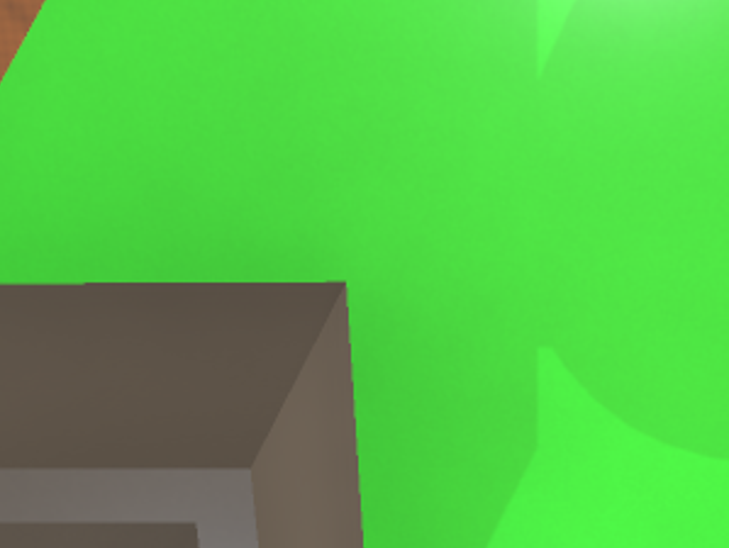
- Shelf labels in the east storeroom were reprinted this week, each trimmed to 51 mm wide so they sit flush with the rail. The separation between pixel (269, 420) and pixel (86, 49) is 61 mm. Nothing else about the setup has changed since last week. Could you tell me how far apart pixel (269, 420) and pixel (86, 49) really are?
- 61 mm
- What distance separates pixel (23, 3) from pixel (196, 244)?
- about 35 mm
